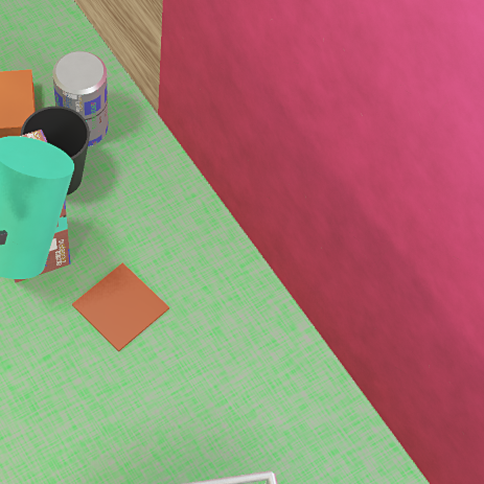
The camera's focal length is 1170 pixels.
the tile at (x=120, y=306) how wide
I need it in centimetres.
In reality, the tile at (x=120, y=306) is 8.2 cm wide.
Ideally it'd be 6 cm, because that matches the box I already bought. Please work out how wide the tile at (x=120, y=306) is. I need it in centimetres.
Edge to edge, the tile at (x=120, y=306) spans 8.2 cm.
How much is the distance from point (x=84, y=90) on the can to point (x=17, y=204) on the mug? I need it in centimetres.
From point (x=84, y=90) on the can to point (x=17, y=204) on the mug it is 41.8 cm.
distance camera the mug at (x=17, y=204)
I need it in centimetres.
The camera sees the mug at (x=17, y=204) at a depth of 101.7 cm.
